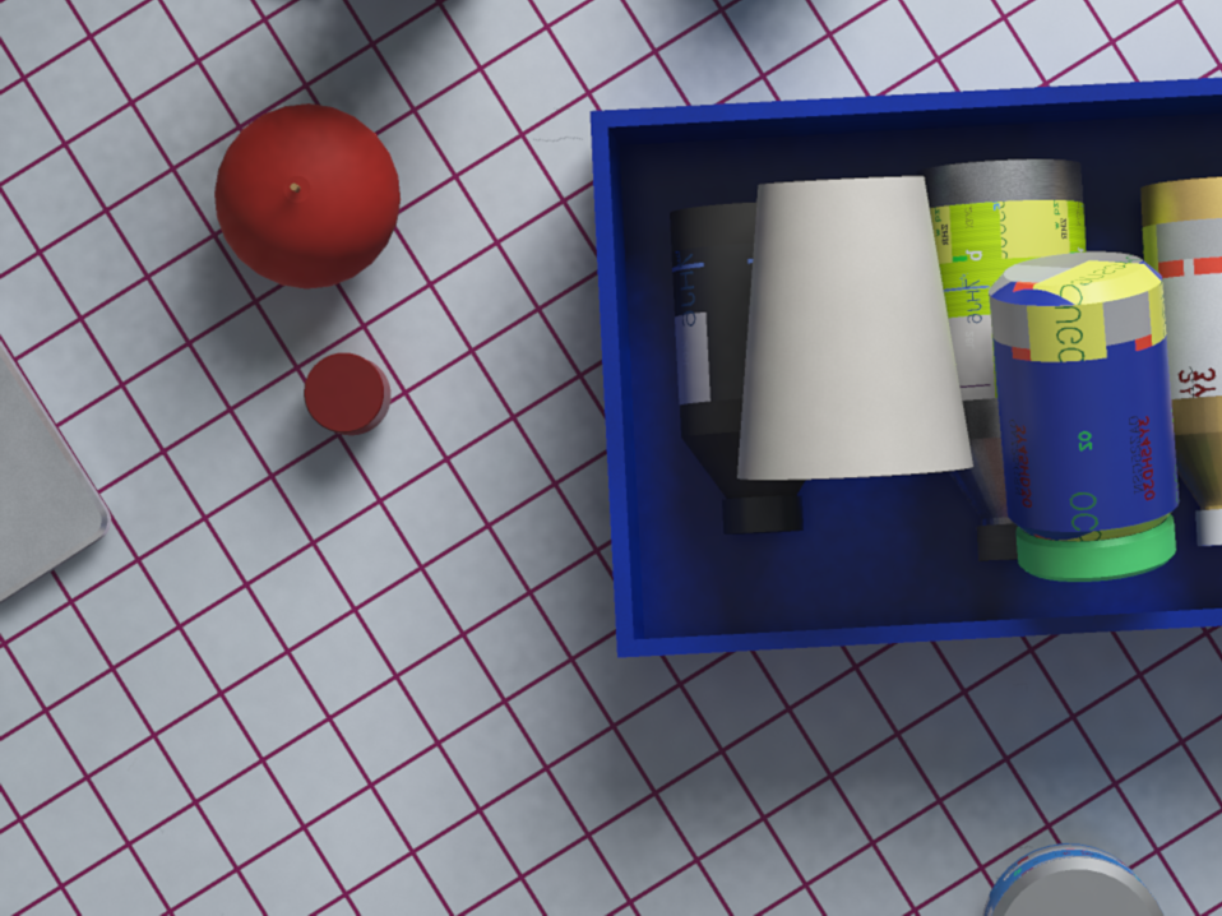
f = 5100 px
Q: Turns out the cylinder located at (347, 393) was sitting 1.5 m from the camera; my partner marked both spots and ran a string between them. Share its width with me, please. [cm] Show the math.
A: Depth ≈ 150.0 cm, as given
Edge pixels: (309, 375), (386, 413)
Apparent size = √((386 - 309)² + (413 - 375)²) = 86 px
Real size = depth · apparent size / focal length = 150.0 · 86 / 5100 = 2.5 cm
